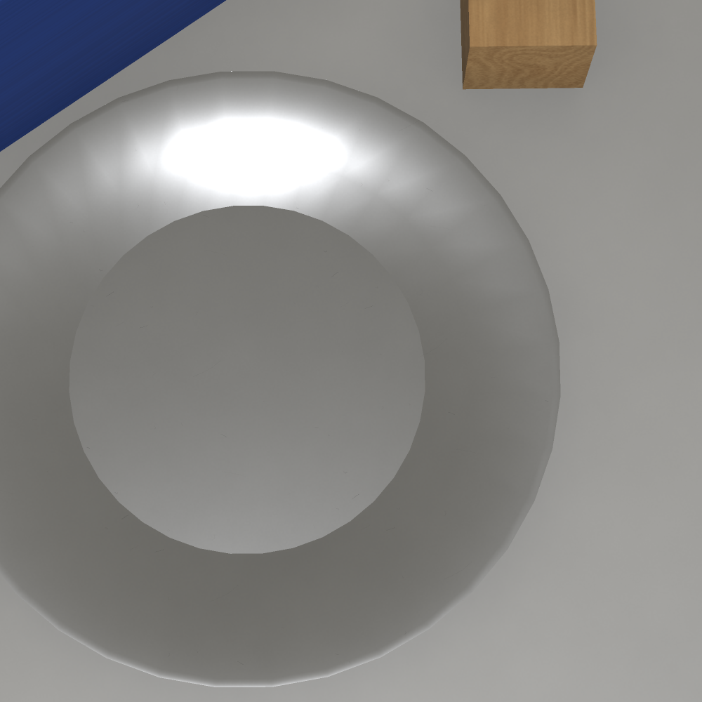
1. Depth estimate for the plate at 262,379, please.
79.1 centimeters
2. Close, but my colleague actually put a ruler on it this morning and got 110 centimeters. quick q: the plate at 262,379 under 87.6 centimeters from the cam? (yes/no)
no
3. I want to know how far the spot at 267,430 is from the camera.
109.4 centimeters
